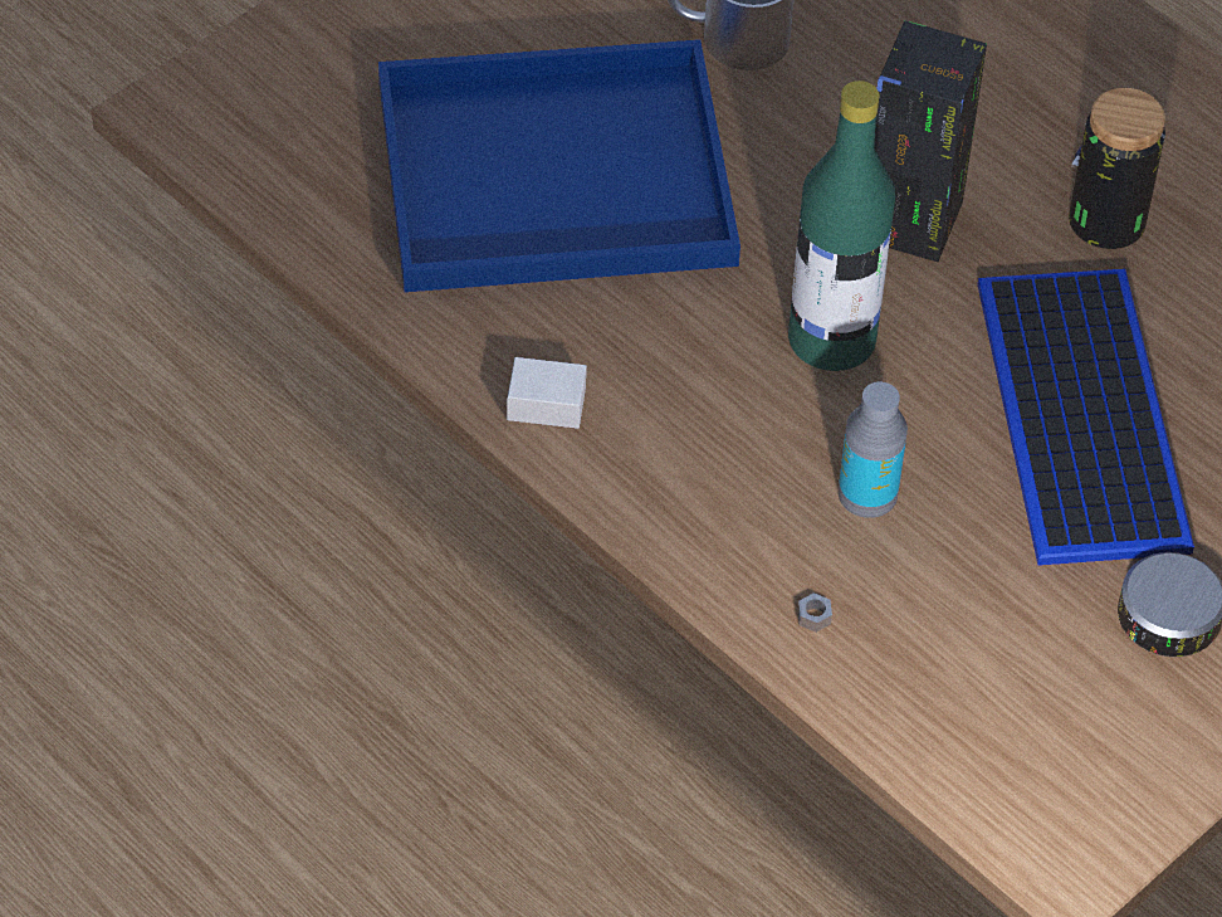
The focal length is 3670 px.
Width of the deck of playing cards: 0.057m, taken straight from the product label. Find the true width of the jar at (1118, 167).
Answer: 0.07m
